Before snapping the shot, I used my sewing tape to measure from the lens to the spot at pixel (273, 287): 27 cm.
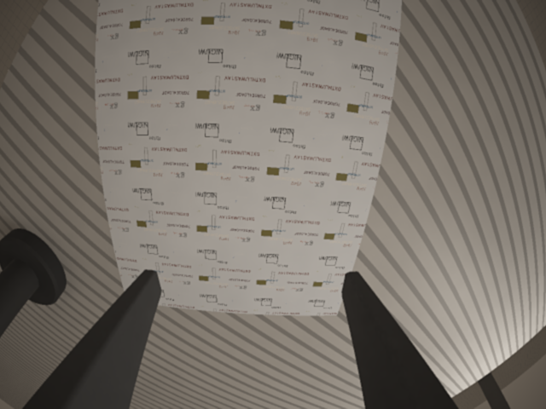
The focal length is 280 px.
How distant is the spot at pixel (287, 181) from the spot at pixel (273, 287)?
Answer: 11 cm.
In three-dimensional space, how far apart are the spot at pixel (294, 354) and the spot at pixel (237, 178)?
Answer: 24.1 cm.
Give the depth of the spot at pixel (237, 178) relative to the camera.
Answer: 22 cm.
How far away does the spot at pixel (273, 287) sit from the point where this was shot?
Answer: 27 cm.
